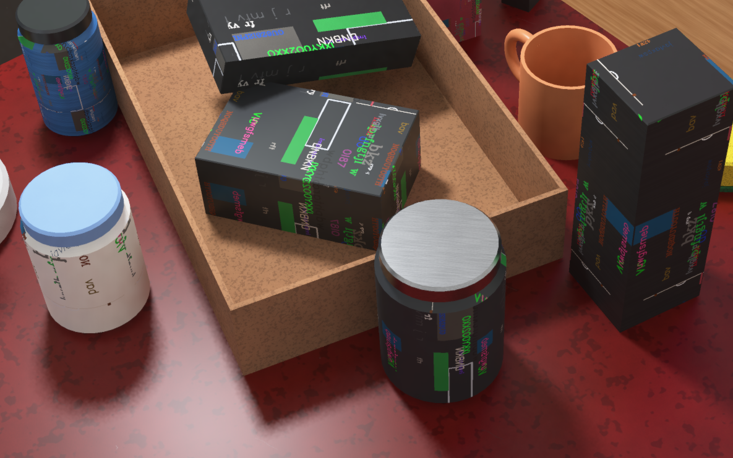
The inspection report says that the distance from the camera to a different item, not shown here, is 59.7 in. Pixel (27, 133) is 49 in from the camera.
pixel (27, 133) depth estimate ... 49 in
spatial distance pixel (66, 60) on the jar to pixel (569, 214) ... 17.3 in
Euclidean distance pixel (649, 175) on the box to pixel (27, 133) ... 23 in
